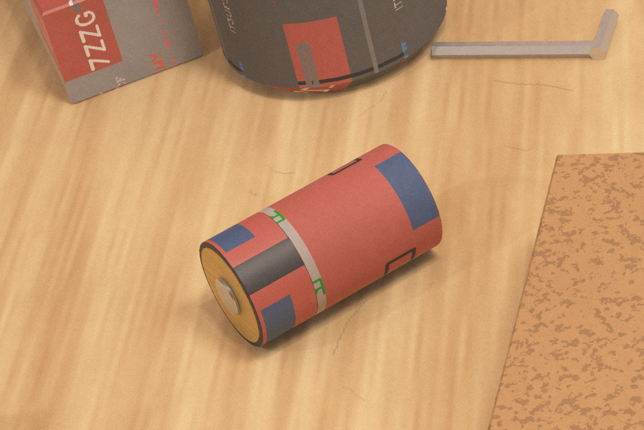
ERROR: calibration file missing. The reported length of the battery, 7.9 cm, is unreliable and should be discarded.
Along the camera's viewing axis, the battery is 56.4 cm out.
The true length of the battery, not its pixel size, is 6.8 cm.
